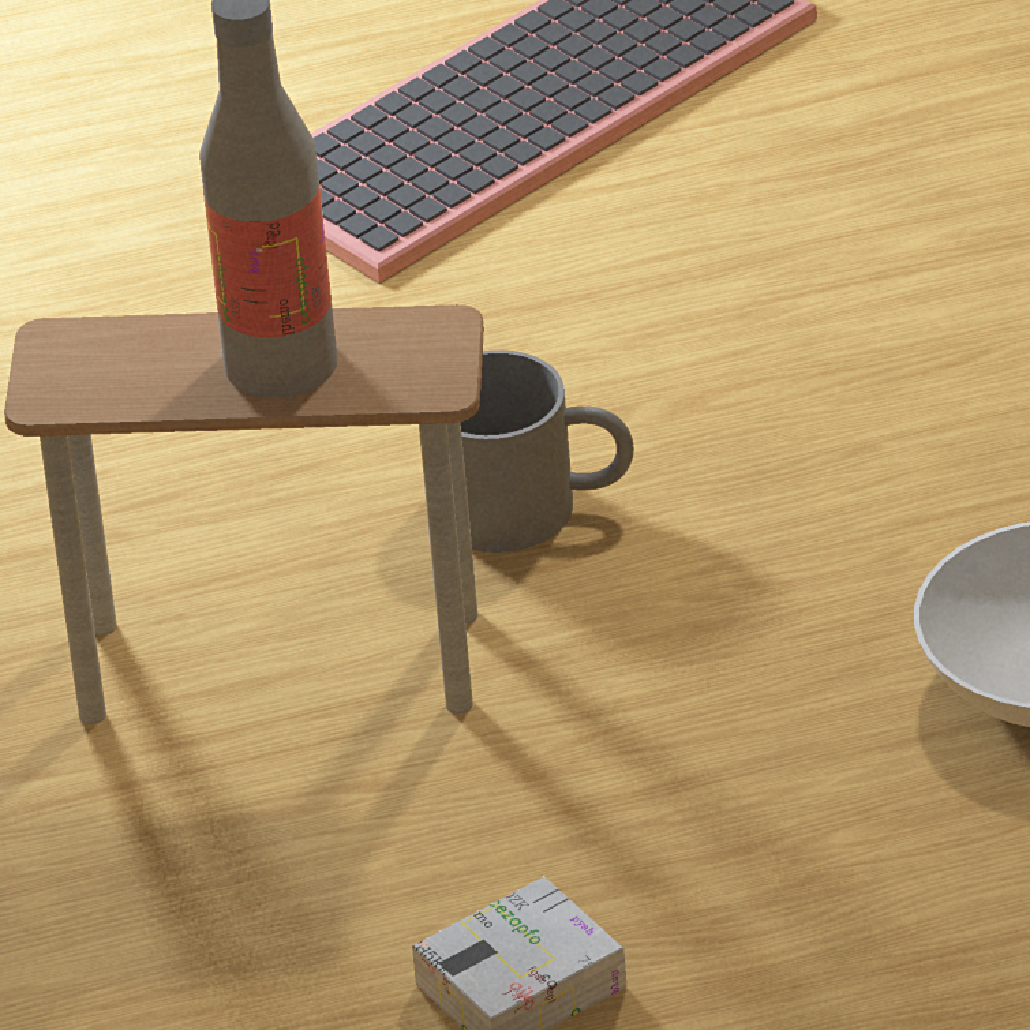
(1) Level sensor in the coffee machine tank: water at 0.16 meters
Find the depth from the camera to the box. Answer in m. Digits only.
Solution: 3.49
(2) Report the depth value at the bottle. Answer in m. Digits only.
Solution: 3.5
